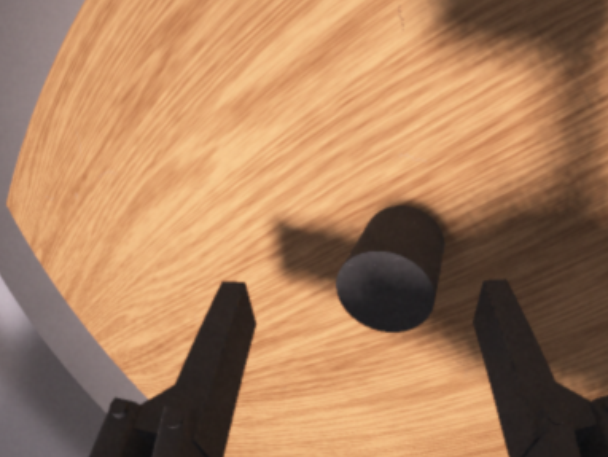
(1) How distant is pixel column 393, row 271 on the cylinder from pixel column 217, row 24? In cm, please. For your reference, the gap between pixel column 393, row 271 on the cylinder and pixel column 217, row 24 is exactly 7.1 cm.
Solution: 7.1
